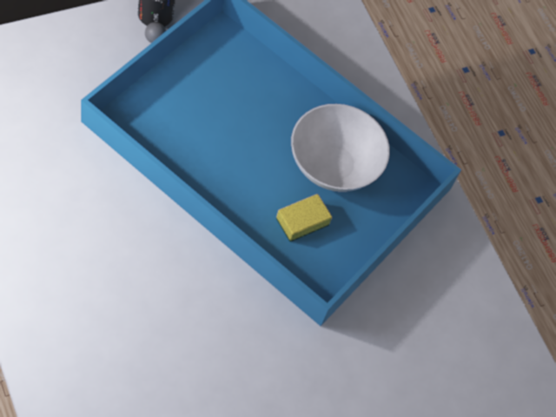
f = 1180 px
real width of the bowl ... 0.18 meters
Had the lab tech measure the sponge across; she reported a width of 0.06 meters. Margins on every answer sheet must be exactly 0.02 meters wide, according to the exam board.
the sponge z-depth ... 2.14 meters
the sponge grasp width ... 0.06 meters
